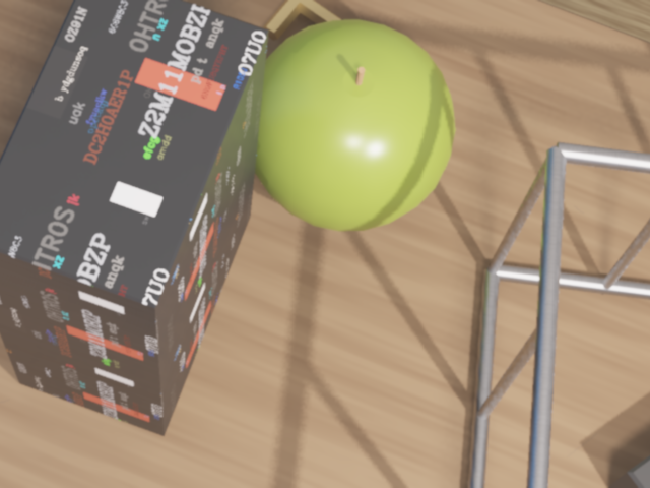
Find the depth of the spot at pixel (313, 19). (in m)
The camera is separated from the spot at pixel (313, 19) by 0.663 metres.
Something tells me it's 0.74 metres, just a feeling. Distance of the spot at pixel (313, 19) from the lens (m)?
The camera is separated from the spot at pixel (313, 19) by 0.663 metres.
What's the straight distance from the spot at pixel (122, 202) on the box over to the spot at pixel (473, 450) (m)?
Measured point to point, the spot at pixel (122, 202) on the box and the spot at pixel (473, 450) are 0.204 metres apart.
